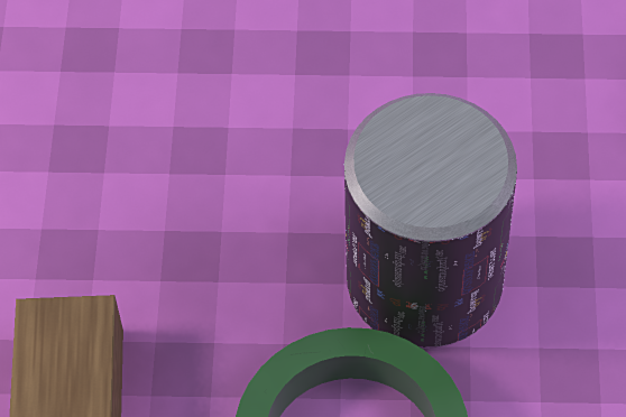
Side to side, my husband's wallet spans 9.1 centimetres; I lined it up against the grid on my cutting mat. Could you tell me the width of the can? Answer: Approximately 7.2 centimetres
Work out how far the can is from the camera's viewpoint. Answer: Approximately 82.4 centimetres
